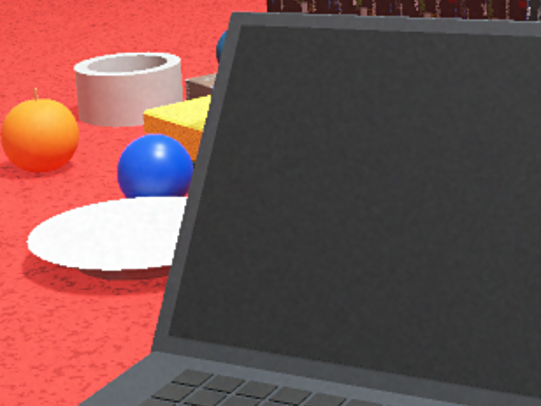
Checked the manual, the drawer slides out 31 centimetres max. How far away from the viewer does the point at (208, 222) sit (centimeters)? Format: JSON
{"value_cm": 79.7}
